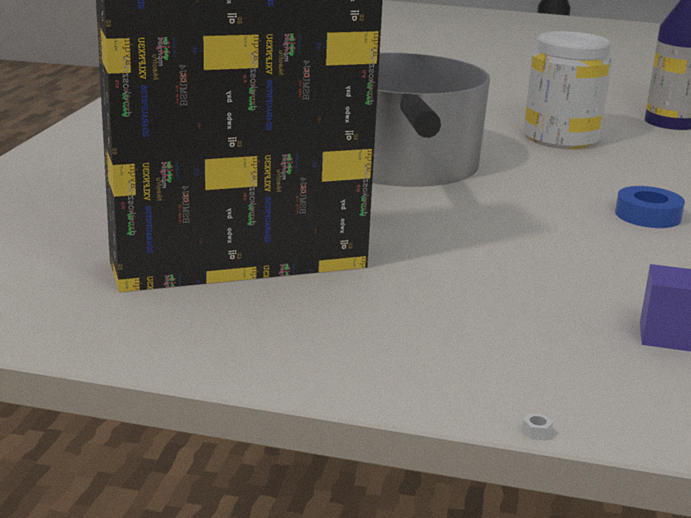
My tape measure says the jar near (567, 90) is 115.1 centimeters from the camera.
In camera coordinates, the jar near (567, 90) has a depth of 115.1 centimeters.
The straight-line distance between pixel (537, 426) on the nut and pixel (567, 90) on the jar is 59.4 centimeters.
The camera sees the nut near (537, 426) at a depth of 64.5 centimeters.
